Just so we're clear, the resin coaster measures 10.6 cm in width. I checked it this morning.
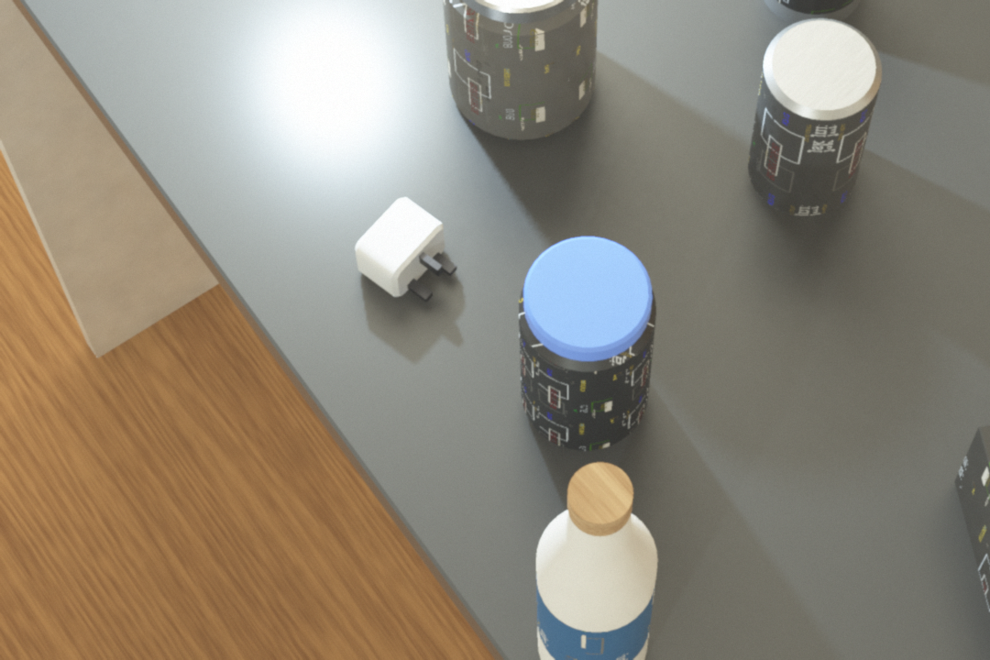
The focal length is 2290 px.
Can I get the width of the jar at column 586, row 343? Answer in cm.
around 7cm
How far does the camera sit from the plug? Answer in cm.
around 131.8cm
